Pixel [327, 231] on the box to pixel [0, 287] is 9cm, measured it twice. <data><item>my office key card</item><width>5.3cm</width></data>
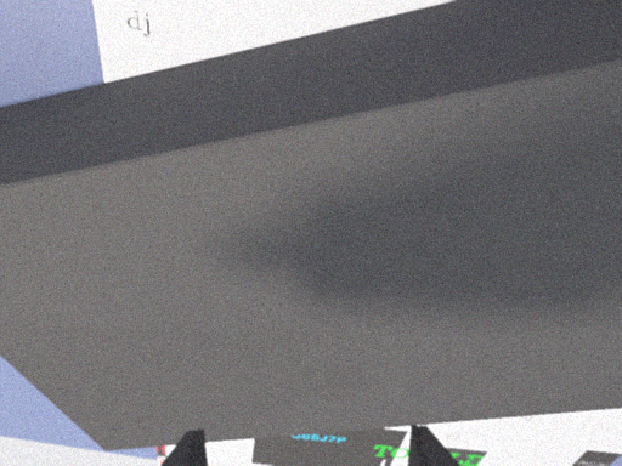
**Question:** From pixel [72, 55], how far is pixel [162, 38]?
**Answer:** ~2.6cm

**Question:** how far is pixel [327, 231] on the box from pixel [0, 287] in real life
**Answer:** 9cm

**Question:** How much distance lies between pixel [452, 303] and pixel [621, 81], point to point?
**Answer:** ~6.7cm

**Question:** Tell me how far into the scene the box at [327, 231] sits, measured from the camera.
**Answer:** ~13.2cm

